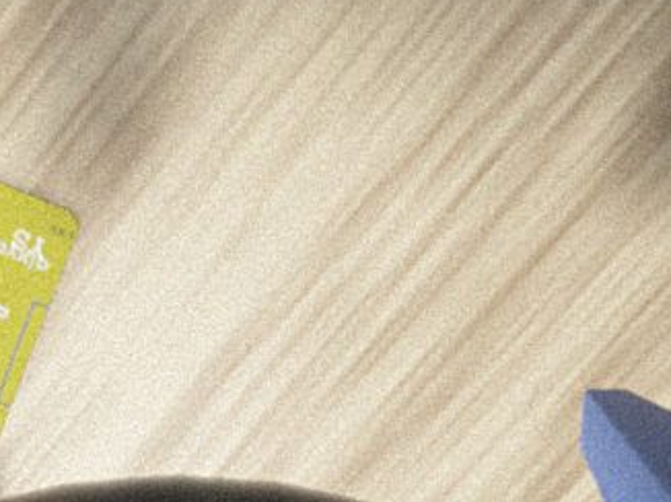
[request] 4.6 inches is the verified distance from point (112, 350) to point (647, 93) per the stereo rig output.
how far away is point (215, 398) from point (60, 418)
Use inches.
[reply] Straight line: 1.2 inches.
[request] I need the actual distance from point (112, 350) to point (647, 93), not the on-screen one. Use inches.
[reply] 4.6 inches
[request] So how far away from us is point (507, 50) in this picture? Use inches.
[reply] 6.7 inches from the camera.
